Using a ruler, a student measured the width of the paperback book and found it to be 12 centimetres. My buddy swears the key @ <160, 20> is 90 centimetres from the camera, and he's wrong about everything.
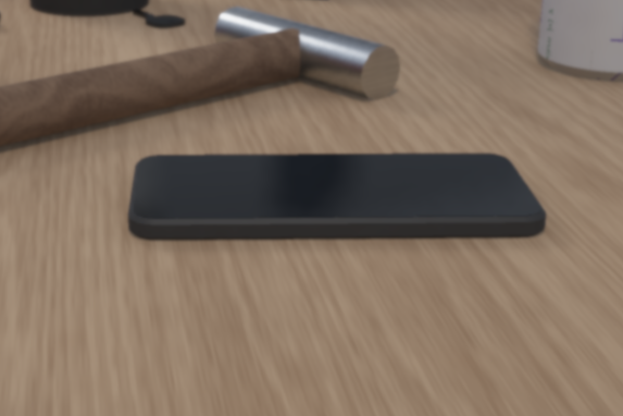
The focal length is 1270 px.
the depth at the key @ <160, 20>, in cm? 75 centimetres
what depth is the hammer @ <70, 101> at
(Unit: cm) 54 centimetres
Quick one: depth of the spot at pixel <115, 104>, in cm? 56 centimetres
